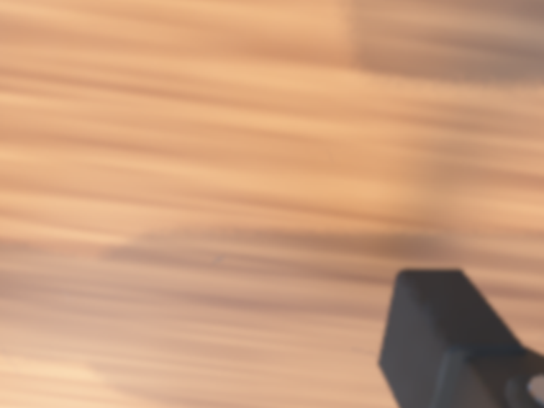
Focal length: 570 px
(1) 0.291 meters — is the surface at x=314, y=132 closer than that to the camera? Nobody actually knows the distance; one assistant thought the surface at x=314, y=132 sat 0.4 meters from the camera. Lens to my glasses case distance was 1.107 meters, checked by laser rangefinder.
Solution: yes
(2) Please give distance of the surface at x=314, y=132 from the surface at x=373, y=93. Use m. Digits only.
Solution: 0.011
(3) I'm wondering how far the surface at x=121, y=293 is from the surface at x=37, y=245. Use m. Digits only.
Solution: 0.019
